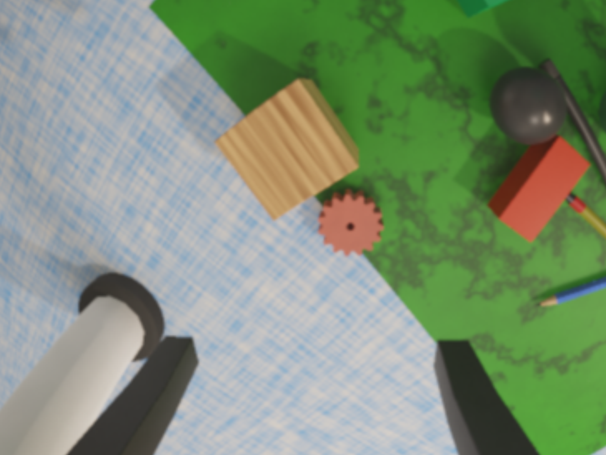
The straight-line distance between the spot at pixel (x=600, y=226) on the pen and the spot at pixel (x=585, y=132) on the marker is 8 cm.
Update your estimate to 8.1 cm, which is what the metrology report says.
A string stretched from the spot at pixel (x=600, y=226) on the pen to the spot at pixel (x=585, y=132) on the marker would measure 8.1 cm.
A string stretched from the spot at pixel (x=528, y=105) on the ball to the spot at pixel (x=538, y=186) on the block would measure 6.3 cm.
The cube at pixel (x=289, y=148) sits 22.9 cm from the camera.
